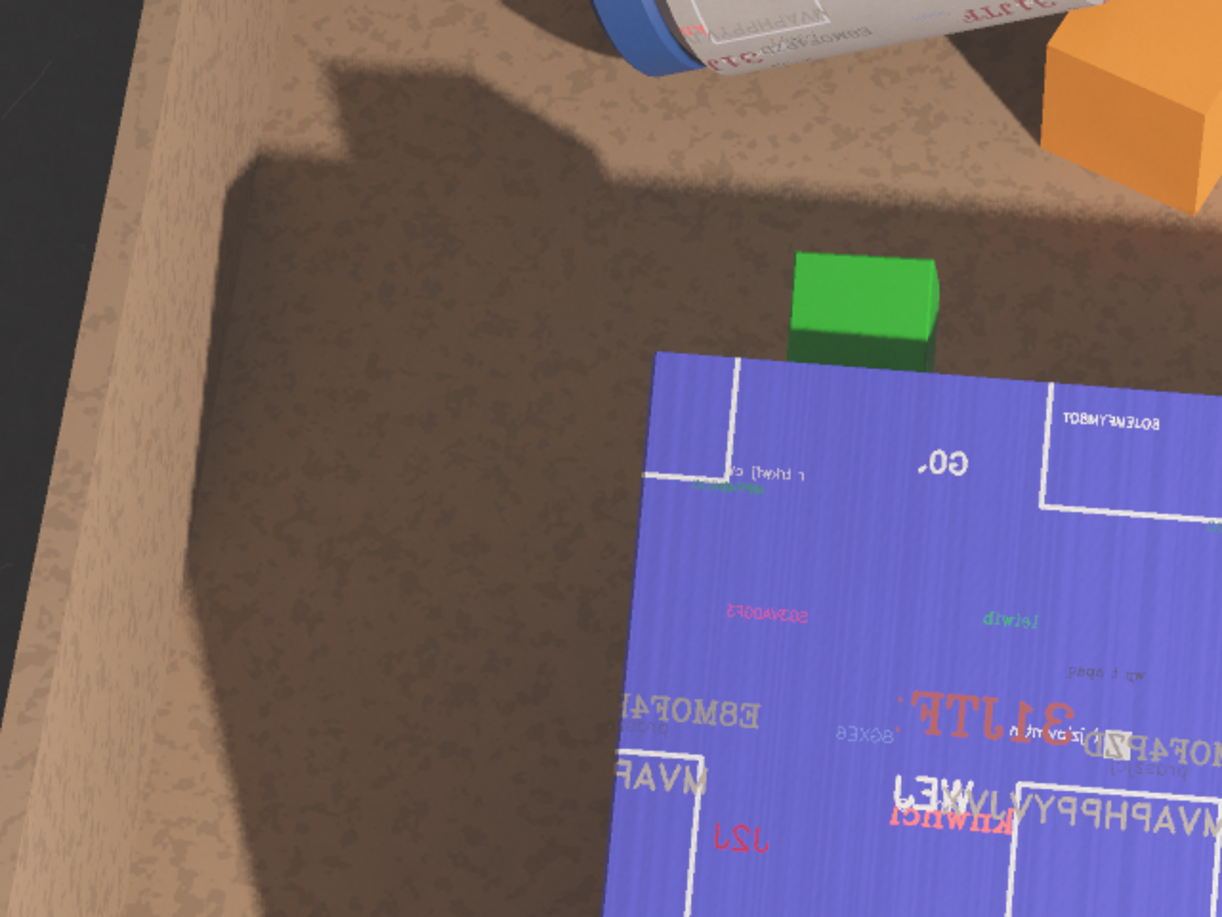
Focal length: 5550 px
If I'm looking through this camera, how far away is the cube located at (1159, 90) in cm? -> 124.1 centimetres
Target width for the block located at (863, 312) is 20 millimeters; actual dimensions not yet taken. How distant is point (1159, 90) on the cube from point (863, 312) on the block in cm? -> 13.5 centimetres
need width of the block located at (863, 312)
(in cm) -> 3 centimetres
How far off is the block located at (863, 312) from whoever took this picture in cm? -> 113.7 centimetres
